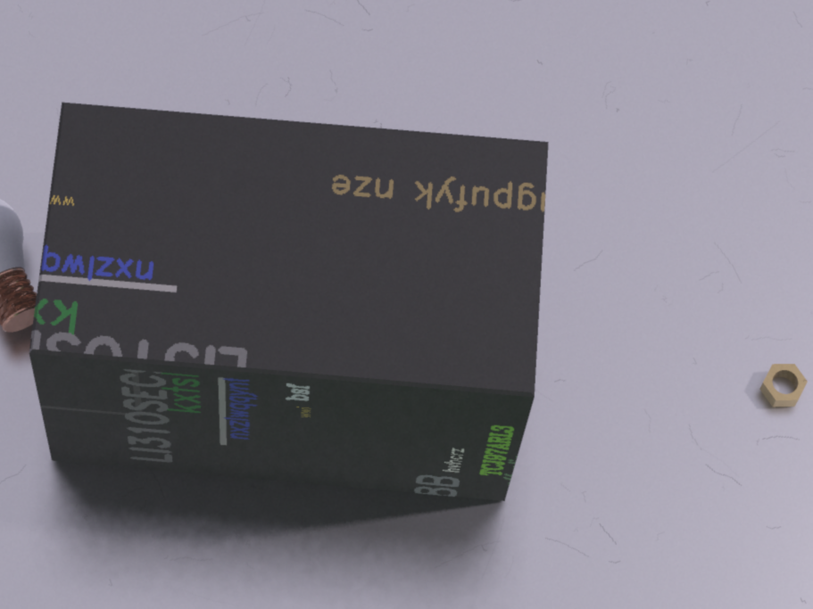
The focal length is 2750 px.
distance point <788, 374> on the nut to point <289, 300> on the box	6 inches
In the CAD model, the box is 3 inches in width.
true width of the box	3 inches
